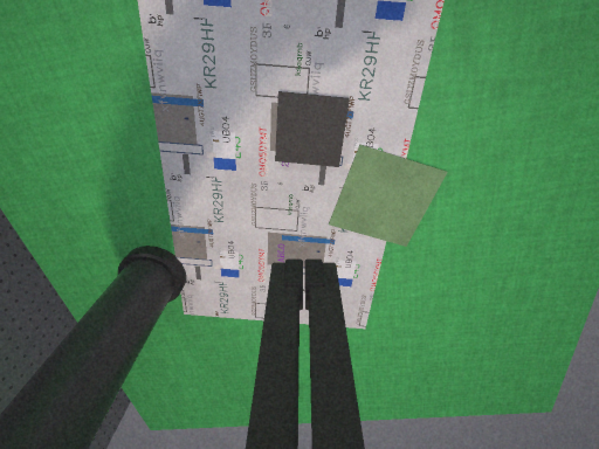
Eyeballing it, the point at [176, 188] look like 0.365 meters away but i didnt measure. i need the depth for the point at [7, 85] The camera is separated from the point at [7, 85] by 0.345 meters.
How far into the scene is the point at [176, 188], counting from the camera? Seen from the camera, the point at [176, 188] lies at a depth of 0.395 meters.
